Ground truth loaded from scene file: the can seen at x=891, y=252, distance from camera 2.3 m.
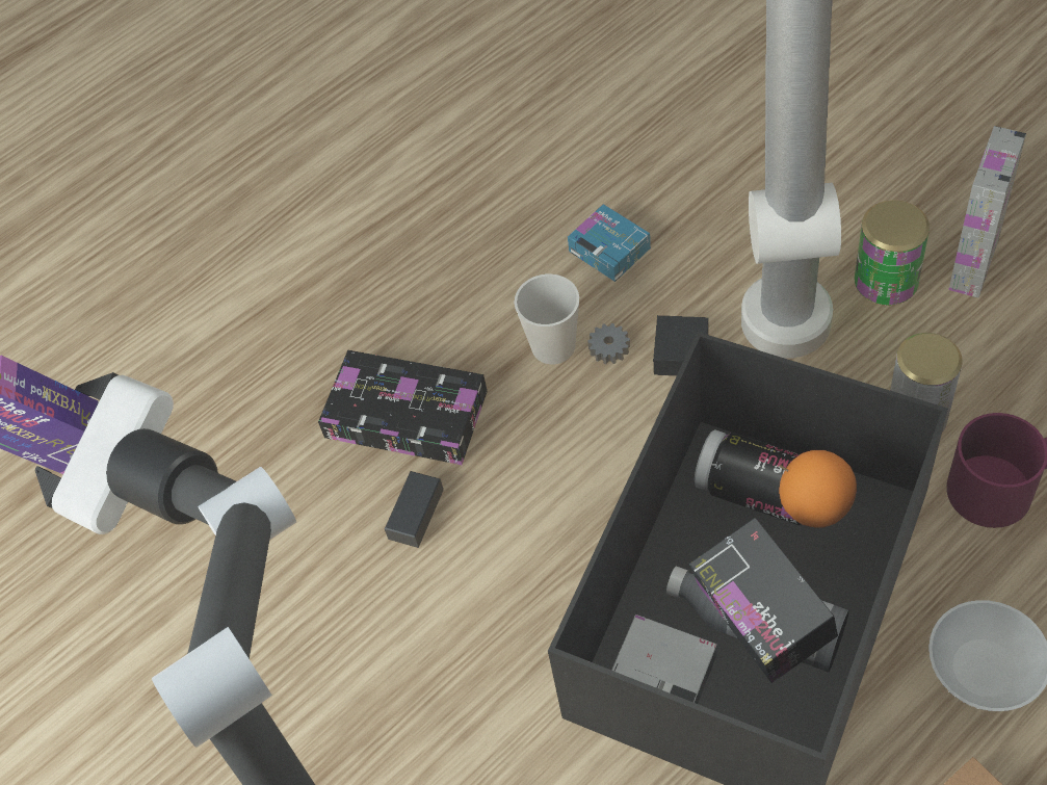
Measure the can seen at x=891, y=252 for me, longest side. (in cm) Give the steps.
Depth = 230.0 cm (your figure)
Opposite edges: (882, 303), (899, 201)
Size in pixels = √((899 − 882)² + (303 − 201)²) = 103 px
Focal length ≈ 1460 px
Physical size = depth × size in pixels ÷ focal length = 230.0 × 103 ÷ 1460 = 16.2 cm
